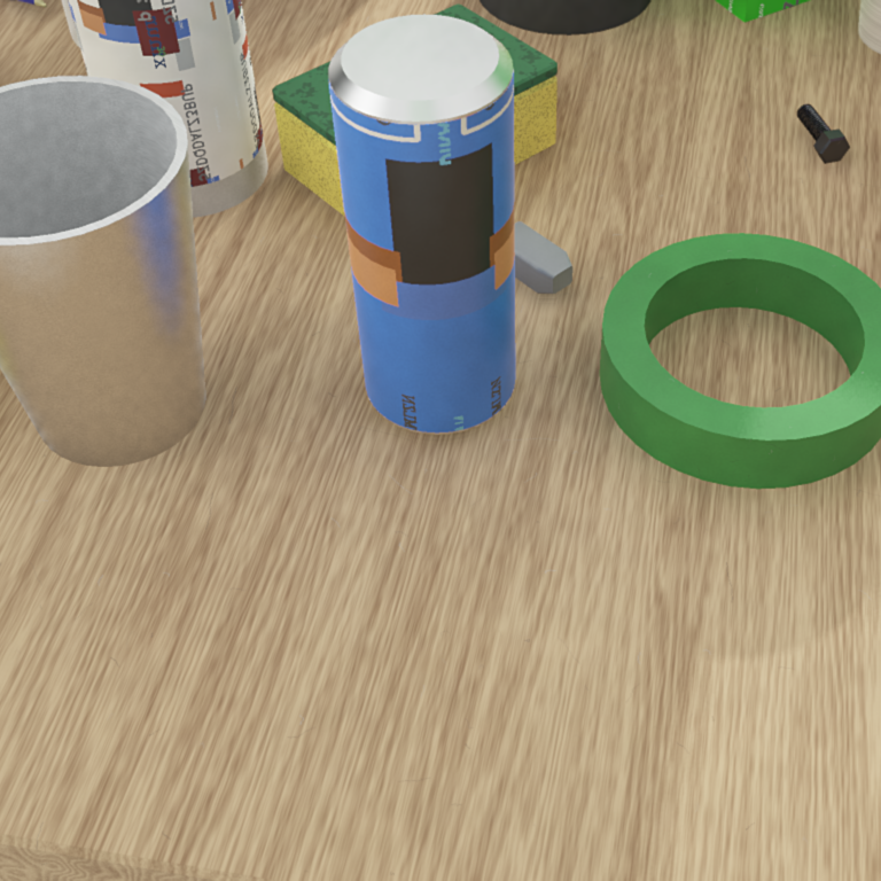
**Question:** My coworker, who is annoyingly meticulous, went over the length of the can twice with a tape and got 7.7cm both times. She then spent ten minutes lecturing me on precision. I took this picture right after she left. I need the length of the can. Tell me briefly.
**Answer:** It's 7.7cm long.

